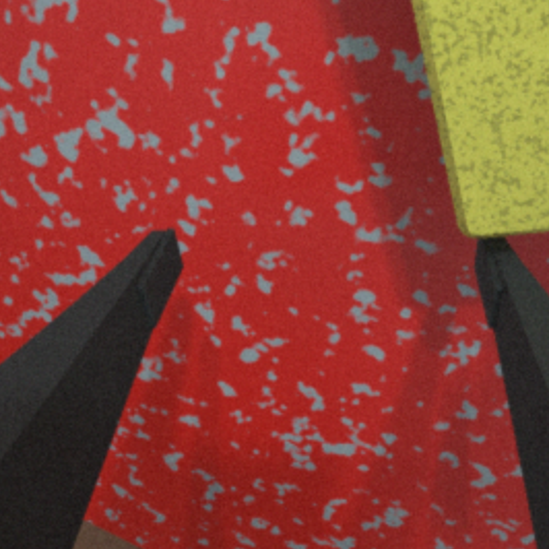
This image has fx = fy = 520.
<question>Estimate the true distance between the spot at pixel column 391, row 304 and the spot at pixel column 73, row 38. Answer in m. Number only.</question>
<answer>0.106</answer>
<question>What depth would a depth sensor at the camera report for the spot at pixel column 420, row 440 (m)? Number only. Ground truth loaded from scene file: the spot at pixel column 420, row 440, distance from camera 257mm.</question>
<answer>0.257</answer>
